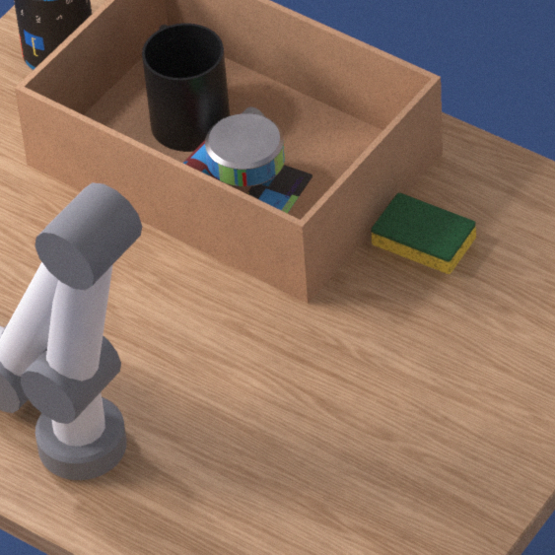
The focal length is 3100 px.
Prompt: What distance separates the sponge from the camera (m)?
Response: Around 3.31 m.

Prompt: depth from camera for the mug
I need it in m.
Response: Around 3.37 m.

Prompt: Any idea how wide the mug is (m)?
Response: Around 0.09 m.

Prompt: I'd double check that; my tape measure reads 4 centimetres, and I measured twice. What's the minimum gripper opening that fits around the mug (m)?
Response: 0.04 m.

